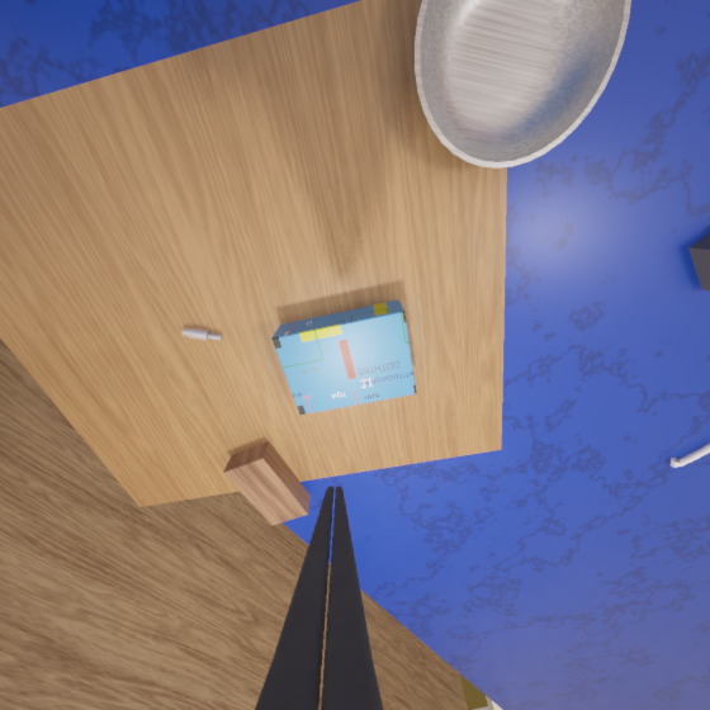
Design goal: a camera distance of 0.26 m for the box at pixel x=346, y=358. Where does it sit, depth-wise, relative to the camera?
0.227 m.

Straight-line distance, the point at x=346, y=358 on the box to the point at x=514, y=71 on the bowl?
0.21 m.

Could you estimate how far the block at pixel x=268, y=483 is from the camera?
0.299 m.

